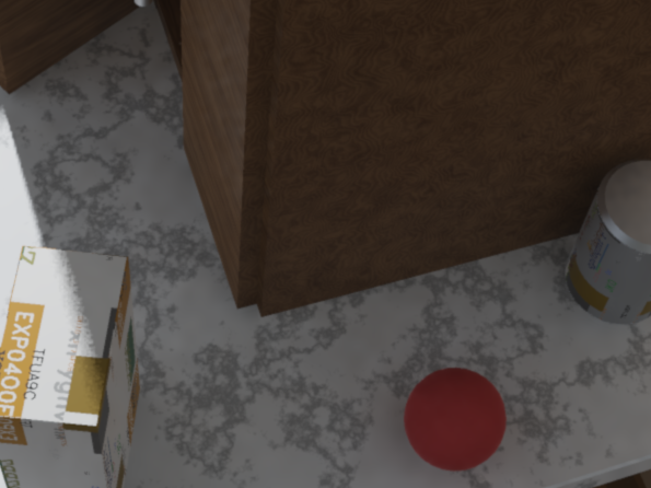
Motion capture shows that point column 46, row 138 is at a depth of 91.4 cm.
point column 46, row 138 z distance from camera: 91.4 cm.
